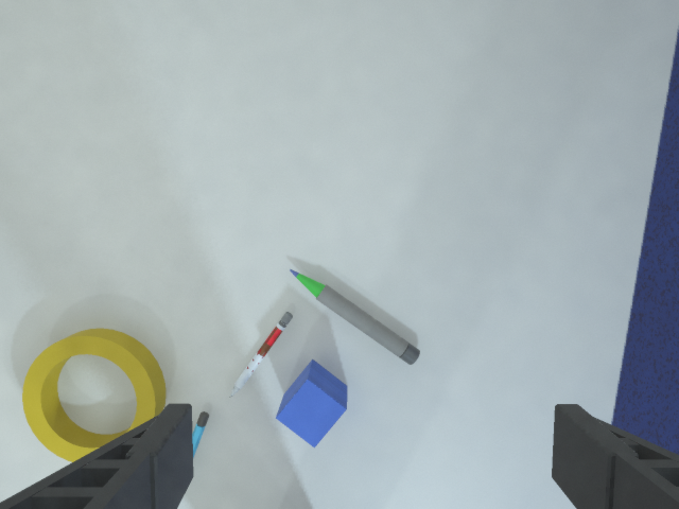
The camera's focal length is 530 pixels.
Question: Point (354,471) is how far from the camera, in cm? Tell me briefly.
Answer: The depth is 44 cm.

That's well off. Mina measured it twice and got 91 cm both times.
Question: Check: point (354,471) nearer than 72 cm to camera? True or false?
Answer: false

